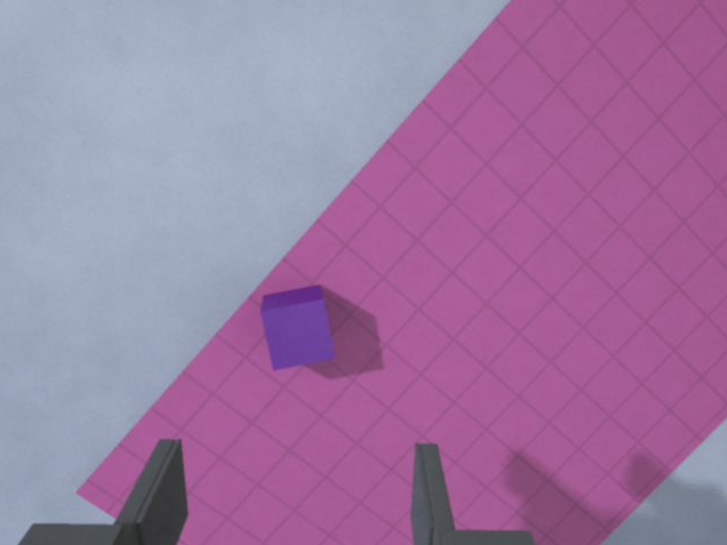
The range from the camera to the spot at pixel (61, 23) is 20.1 cm.
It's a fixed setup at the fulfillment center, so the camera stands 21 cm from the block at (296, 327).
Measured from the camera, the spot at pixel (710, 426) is 26.9 cm away.
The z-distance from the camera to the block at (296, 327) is 21 cm.
